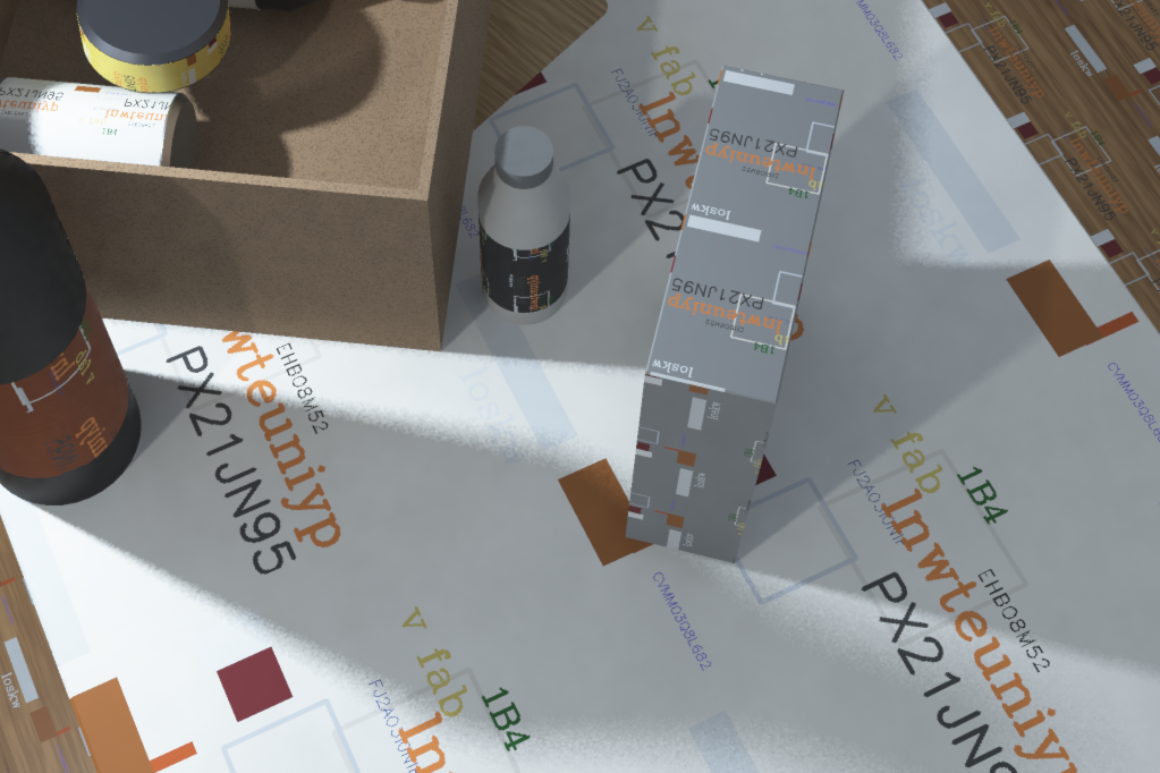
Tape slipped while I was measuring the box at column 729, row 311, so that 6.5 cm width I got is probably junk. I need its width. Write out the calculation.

Distance ≈ 89.5 cm
Opposite edges: (664, 296), (792, 327)
Span in pixels = √((792 − 664)² + (327 − 296)²) = 132 px
Focal length ≈ 1980 px
Physical span = distance × span in pixels / focal length = 89.5 × 132 / 1980 = 6.0 cm
